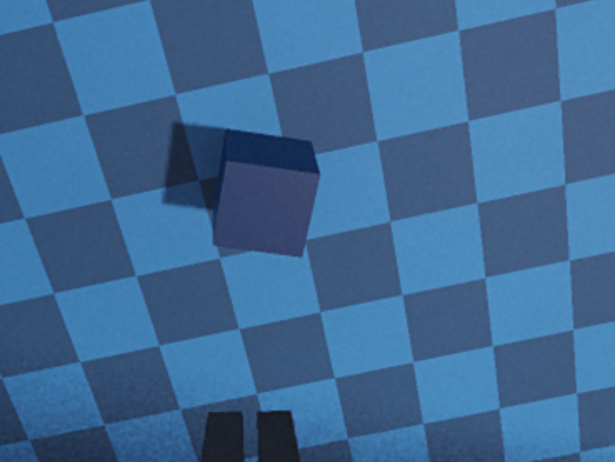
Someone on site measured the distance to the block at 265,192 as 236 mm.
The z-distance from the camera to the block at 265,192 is 236 mm.
